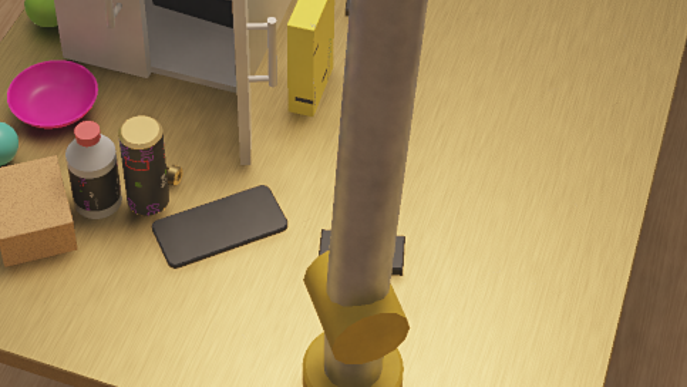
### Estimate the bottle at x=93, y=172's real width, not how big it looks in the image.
0.06 m.

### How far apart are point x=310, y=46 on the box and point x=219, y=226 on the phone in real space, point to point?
0.25 m.

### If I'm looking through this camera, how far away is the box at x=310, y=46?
1.84 m.

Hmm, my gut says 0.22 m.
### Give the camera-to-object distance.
1.84 m.

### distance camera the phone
1.8 m.

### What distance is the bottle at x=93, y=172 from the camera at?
1.76 m.

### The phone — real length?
0.16 m.

